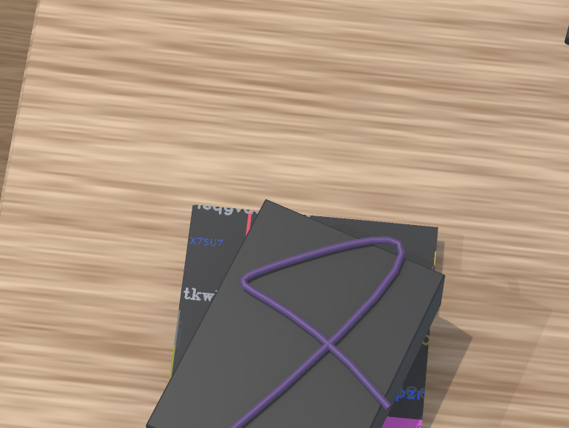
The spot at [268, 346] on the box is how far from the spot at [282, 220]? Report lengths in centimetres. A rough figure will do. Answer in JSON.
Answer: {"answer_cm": 7}
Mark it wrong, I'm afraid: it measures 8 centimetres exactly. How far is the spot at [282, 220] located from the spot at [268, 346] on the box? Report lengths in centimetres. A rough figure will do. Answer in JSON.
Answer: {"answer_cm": 8}
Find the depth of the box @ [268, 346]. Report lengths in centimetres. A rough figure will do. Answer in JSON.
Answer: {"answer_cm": 131}
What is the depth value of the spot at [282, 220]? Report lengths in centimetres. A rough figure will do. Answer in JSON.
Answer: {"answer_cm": 135}
